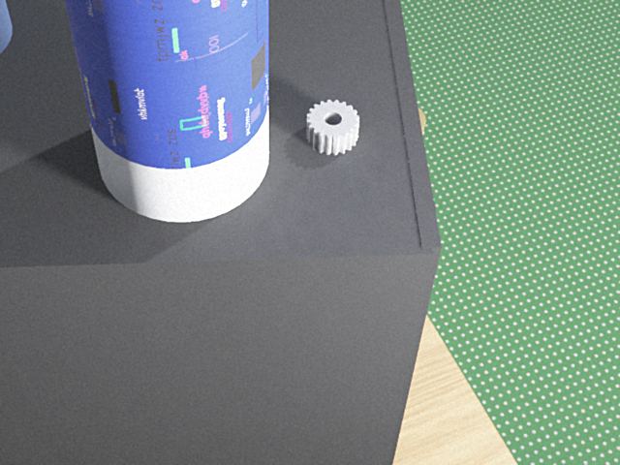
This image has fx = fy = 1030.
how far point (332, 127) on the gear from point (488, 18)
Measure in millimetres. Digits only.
2287
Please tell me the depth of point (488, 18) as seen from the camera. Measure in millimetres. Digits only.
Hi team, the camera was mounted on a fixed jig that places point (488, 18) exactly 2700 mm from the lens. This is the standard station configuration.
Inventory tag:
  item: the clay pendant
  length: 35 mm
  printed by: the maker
2700
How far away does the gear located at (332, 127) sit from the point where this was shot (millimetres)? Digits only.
531
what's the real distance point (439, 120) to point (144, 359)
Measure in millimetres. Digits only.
1982
